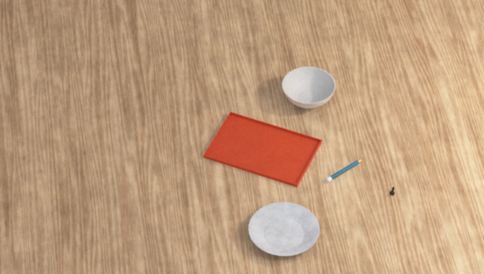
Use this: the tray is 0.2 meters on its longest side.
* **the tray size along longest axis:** 0.2 meters
